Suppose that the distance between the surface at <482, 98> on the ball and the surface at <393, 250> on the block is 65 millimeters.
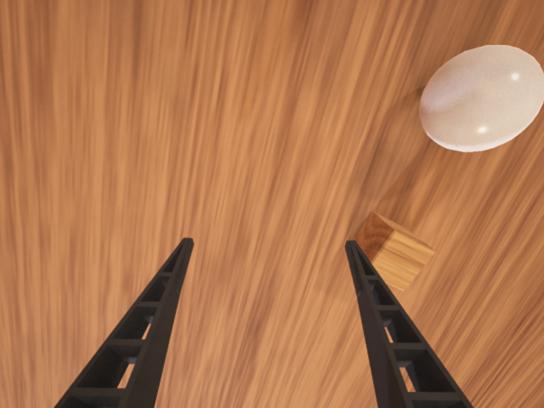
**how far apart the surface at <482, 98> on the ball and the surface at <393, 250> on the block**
65 millimeters

